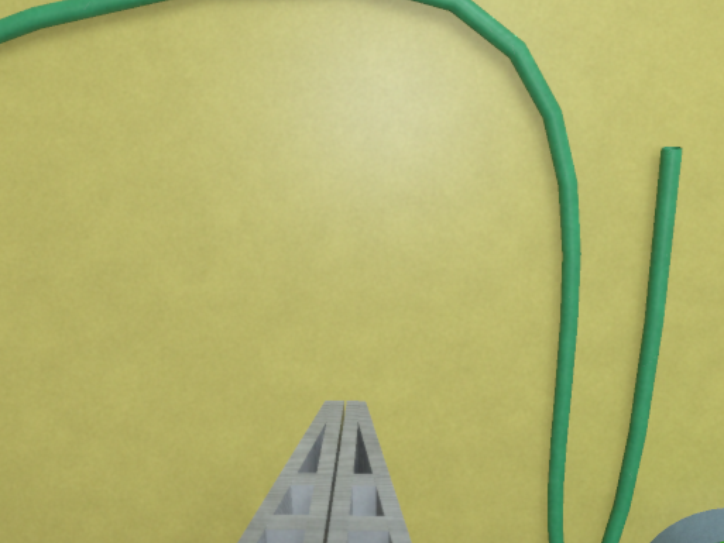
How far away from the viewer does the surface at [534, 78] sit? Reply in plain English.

Looks like 16.4 cm.

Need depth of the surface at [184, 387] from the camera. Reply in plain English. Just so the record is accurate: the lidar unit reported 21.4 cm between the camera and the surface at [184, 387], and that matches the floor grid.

It's 21.4 cm.

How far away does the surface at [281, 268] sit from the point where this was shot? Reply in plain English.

The camera is 19.6 cm from the surface at [281, 268].

